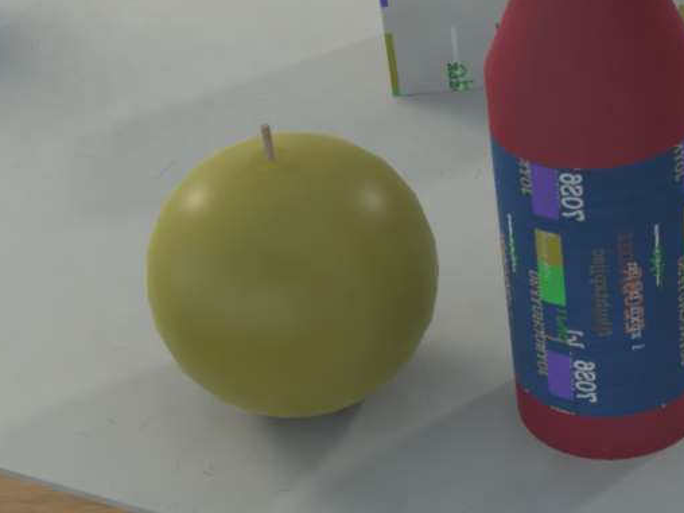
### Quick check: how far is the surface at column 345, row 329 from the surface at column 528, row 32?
3.8 inches

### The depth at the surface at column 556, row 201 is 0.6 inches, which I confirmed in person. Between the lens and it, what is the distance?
About 16.1 inches, going by the photo. Is 0.6 inches a typo?

